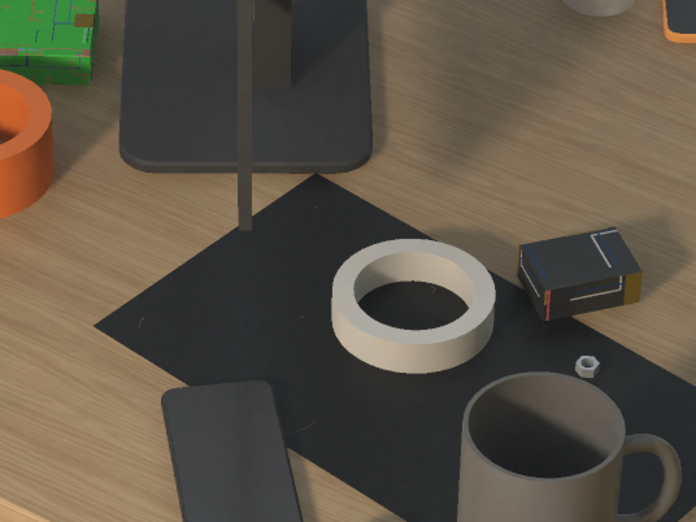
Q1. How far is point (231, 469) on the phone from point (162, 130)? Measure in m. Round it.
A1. 0.3 m.

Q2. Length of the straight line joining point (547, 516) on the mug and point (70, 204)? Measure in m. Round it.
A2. 0.5 m.

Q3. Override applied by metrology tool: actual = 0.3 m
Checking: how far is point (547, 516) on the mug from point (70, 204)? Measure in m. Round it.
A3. 0.3 m.

